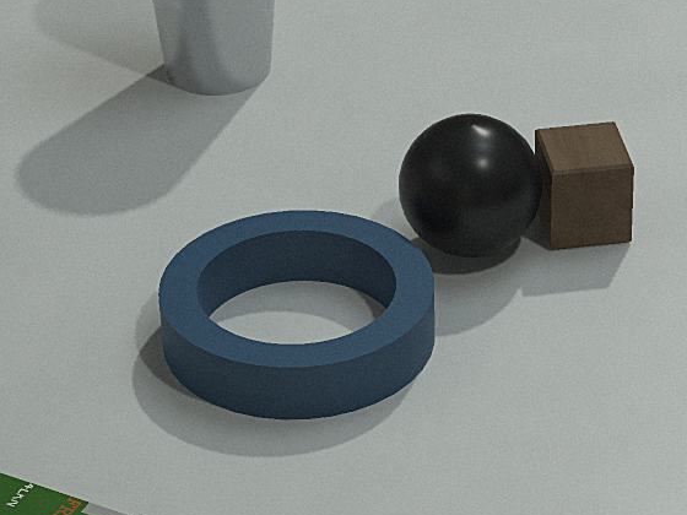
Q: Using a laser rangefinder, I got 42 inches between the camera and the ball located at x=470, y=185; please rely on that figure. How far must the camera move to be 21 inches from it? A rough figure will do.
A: 21 inches.
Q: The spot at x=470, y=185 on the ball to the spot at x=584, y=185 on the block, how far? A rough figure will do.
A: ~2 inches.
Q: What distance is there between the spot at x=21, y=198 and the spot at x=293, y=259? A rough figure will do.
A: ~5 inches.
